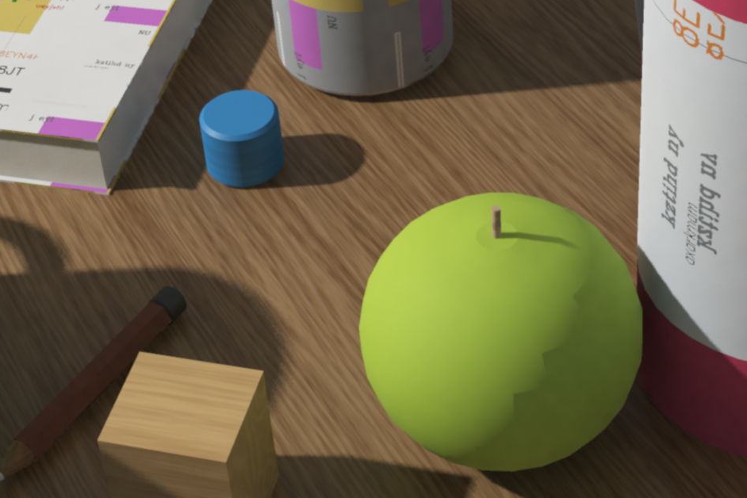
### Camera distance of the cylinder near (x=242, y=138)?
~67.6 cm.

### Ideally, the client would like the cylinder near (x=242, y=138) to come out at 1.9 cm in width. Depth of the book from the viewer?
~74.1 cm.

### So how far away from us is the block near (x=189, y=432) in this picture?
~54.6 cm.

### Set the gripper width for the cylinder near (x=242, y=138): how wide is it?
~2.7 cm.

